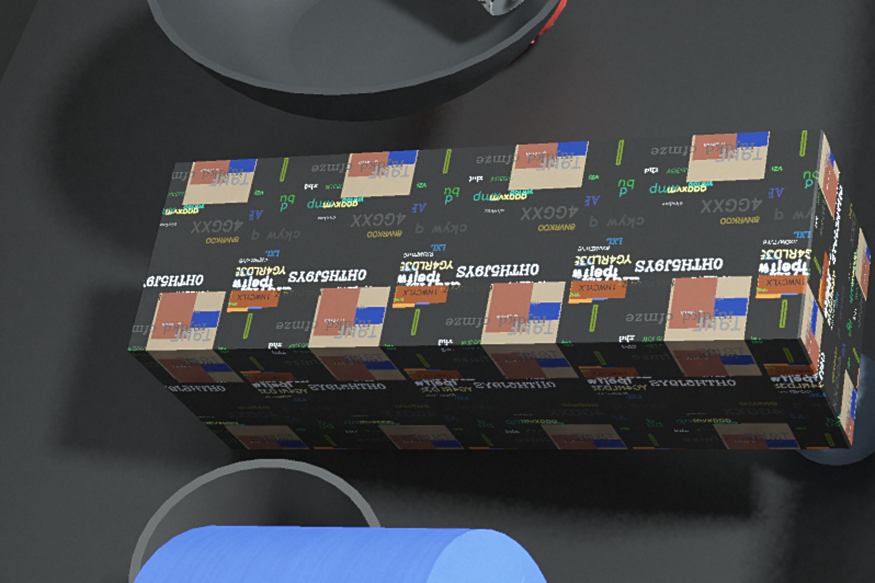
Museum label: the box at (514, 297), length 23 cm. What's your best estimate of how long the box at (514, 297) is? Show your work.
Real size ≈ 23.0 cm, as given
So the length is 23.0 cm.
